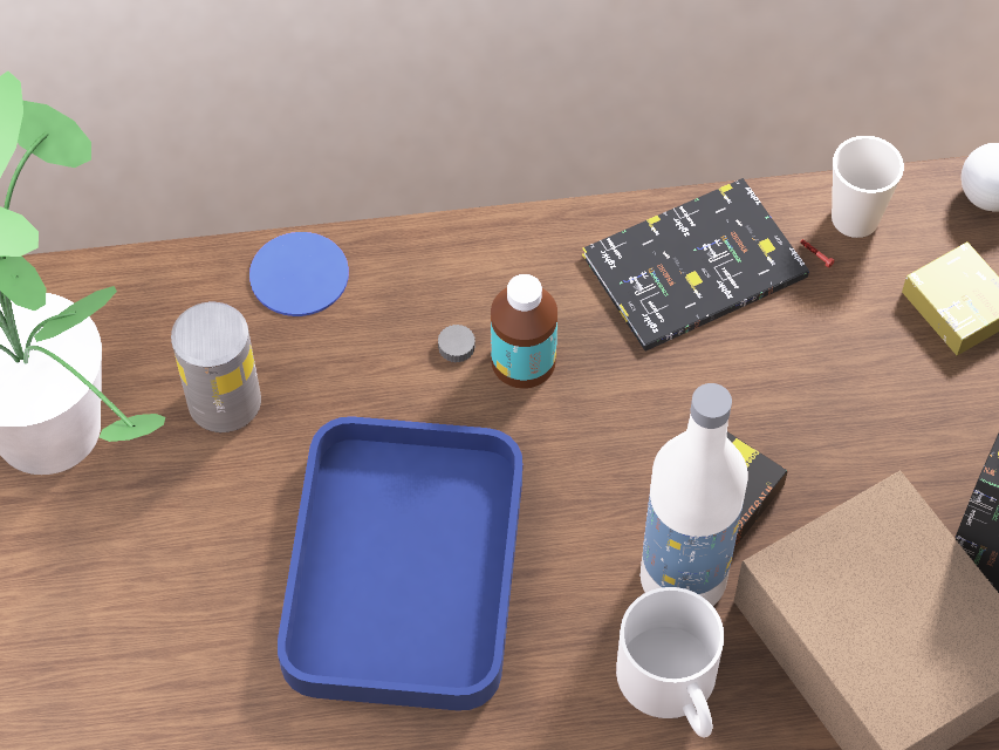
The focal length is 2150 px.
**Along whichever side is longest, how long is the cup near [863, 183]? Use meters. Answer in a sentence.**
The true length of the cup near [863, 183], not its pixel size, is 0.1m.

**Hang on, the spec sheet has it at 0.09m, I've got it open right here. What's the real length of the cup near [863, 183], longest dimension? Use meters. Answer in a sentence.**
The overall length of the cup near [863, 183] works out to 0.09m.

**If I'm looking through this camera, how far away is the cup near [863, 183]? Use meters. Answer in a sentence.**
The distance from the camera to the cup near [863, 183] is 1.94m.

